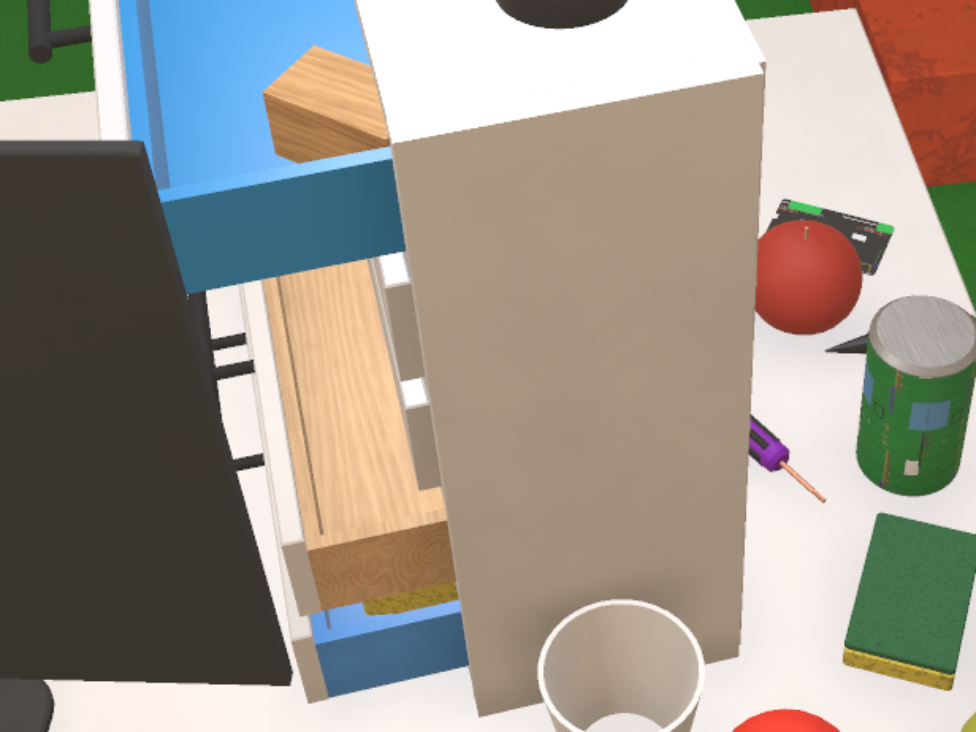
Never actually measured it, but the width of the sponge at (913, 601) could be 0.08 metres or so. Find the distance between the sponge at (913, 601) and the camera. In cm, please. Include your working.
True size ~ 6.3 cm
Edges: (858, 588), (966, 613)
Apparent size = sqrt((966 - 858)**2 + (613 - 588)**2) = 111 px
Focal length ~ 1760 px
Distance from the camera = focal length * true size / apparent size = 1760 * 6.3 / 111 = 99.9 cm
